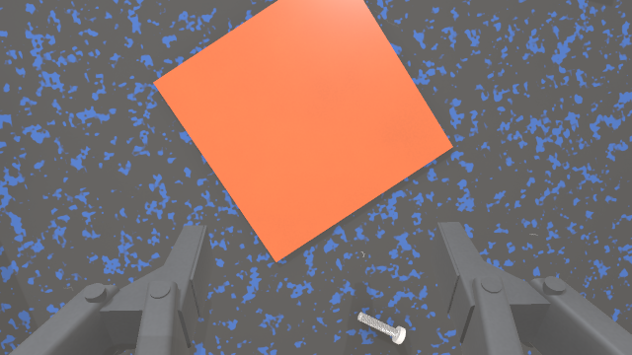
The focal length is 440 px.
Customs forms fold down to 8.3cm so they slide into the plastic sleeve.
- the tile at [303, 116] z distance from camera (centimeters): 19.4
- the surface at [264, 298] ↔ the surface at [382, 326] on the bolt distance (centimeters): 5.6
